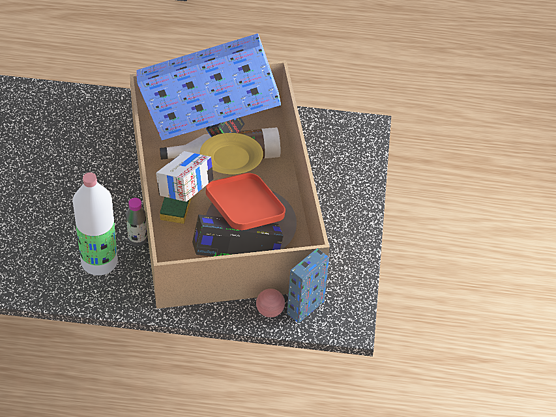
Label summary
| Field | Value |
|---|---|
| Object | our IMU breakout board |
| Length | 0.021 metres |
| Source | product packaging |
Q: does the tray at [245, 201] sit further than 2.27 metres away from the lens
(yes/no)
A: yes
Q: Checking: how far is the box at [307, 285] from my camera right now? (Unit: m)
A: roughly 2.98 metres
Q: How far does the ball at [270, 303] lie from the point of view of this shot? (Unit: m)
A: roughly 3.04 metres
